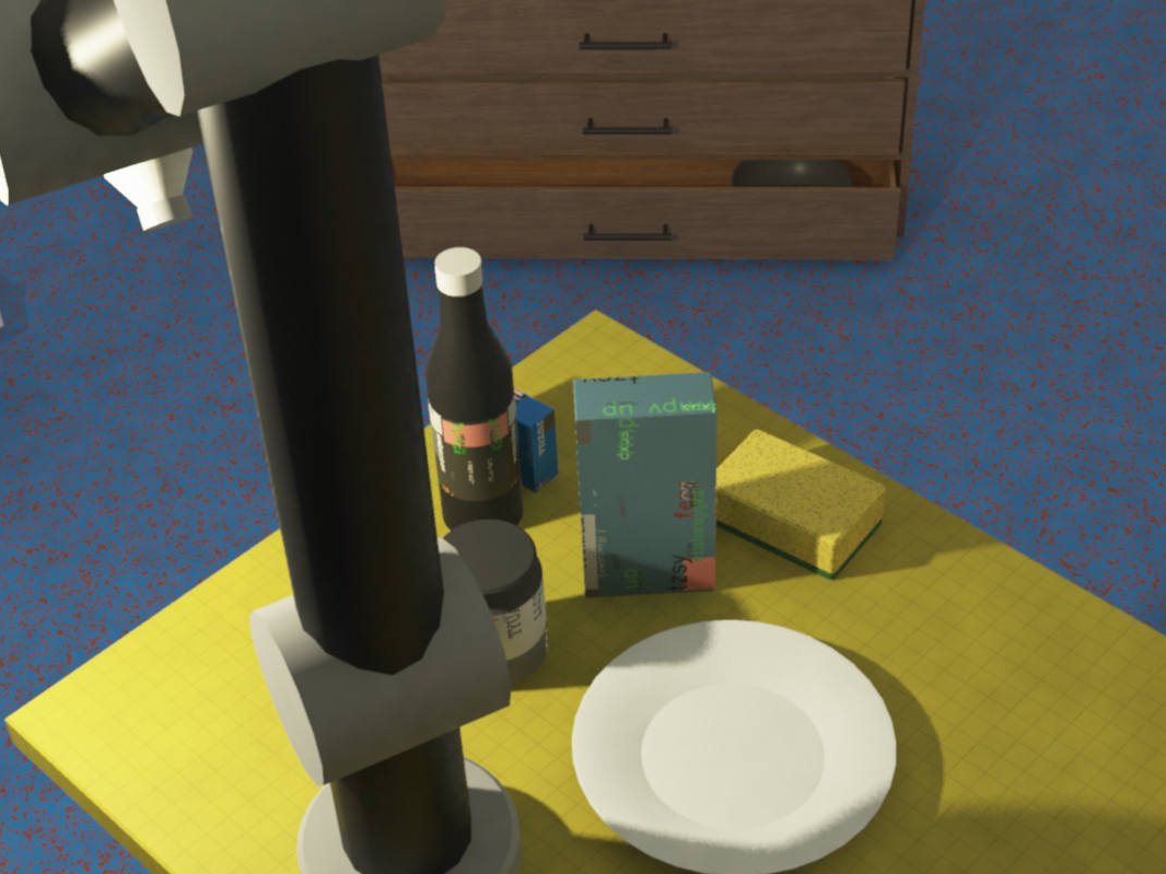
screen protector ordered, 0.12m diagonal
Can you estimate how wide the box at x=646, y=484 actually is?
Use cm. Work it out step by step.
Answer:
Distance from the camera ≈ 132.2 cm
Opposite edges: (579, 488), (715, 481)
Size in the image = √((715 − 579)² + (488 − 481)²) = 136 px
Focal length ≈ 1990 px
Actual size = distance from the camera × size in the image / focal length = 132.2 × 136 / 1990 = 9.0 cm
